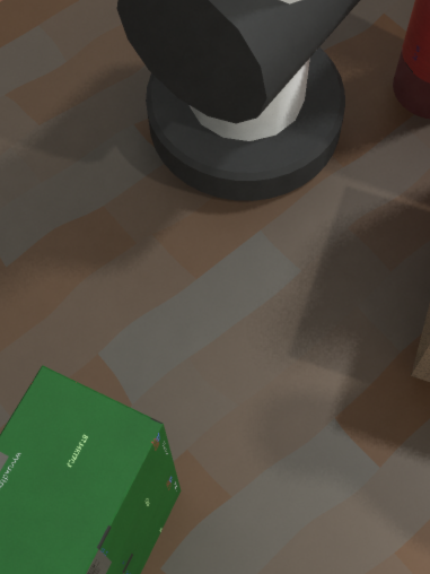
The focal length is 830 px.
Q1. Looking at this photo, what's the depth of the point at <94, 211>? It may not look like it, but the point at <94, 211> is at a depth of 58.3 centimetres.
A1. Using the given value, 58.3 centimetres.

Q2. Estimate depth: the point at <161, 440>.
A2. It's 37.9 centimetres away.

